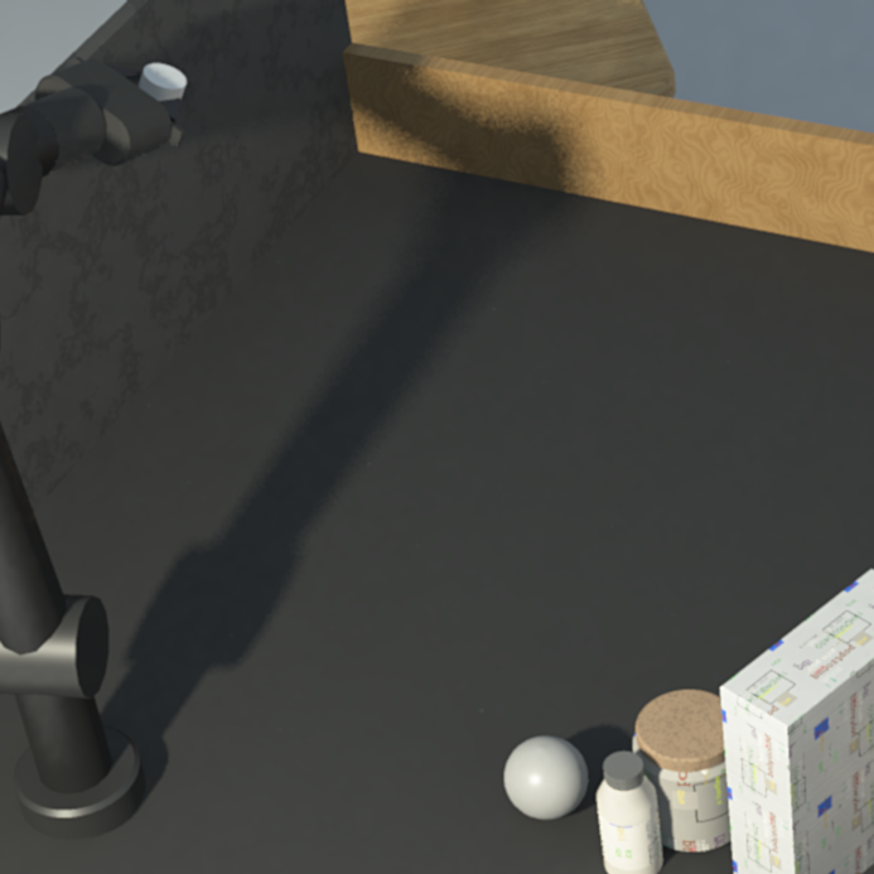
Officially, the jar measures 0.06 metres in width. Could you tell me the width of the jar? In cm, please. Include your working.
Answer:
True span: about 6.0 cm (given)
There's nothing to calculate: the width is 6.0 cm.
